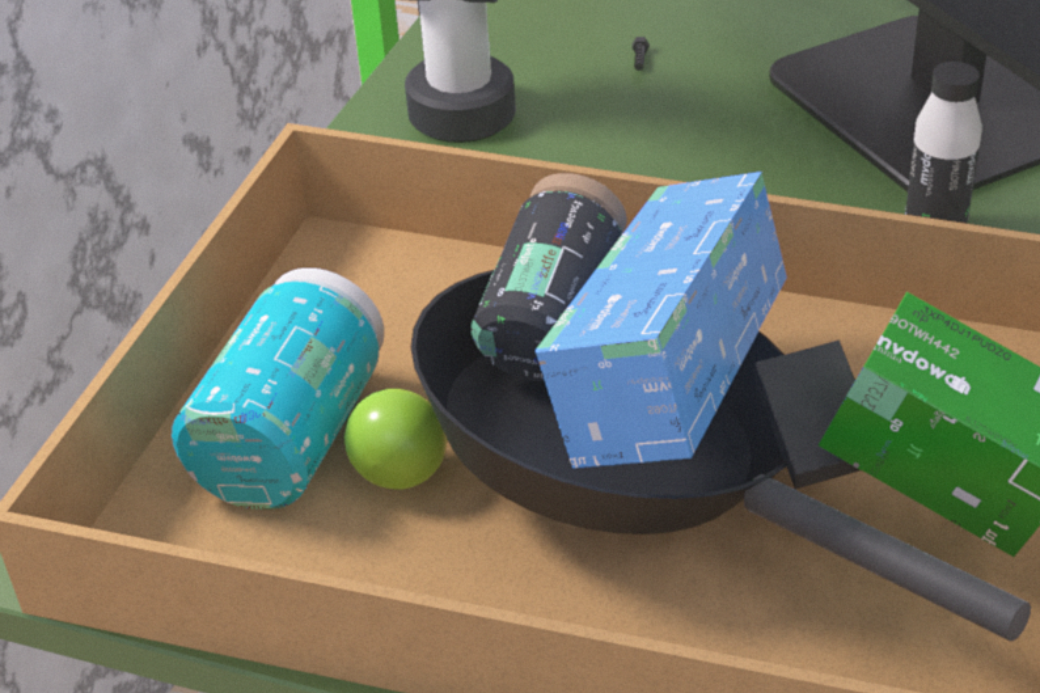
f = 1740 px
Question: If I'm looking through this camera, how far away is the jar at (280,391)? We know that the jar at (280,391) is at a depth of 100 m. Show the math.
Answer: 100 m can't be right, so I'll go by the picture.
Real size ≈ 15.5 cm
Endpoints: (213, 494), (353, 284)
Size in pixels = √((353 − 213)² + (494 − 284)²) = 252 px
Depth = focal length × real size ÷ size in pixels = 1740 × 15.5 ÷ 252 = 107.0 cm
